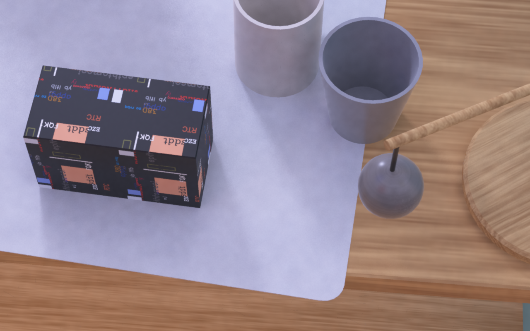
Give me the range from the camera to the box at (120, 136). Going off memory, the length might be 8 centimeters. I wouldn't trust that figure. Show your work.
Real size ≈ 14.6 cm
Endpoints: (26, 123), (211, 148)
Apparent size = √((211 − 26)² + (148 − 123)²) = 187 px
Focal length ≈ 1260 px
Distance from the camera = focal length × real size / apparent size = 1260 × 14.6 / 187 = 98.4 cm
